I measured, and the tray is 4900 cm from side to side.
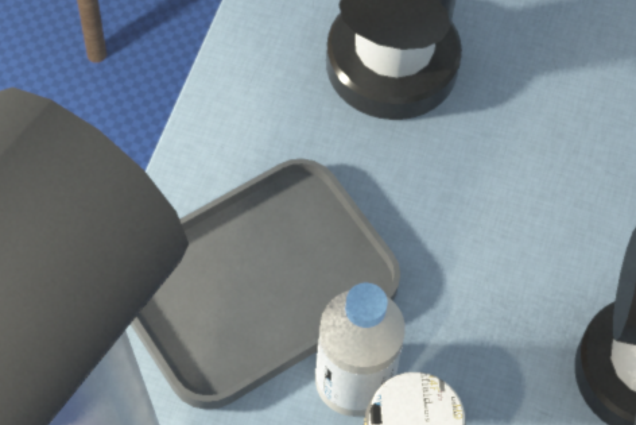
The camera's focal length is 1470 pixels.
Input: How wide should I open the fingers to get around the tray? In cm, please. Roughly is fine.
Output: It looks closer to 22 cm, so I'd double-check that 4900 cm.
